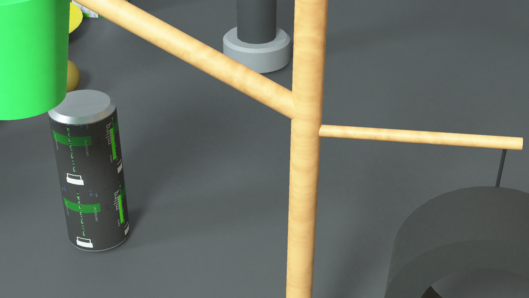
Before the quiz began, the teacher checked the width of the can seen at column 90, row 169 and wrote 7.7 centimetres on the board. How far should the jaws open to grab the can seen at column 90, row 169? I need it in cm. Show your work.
True size ≈ 7.7 cm (given)
There's nothing to calculate: the width is 7.7 cm.
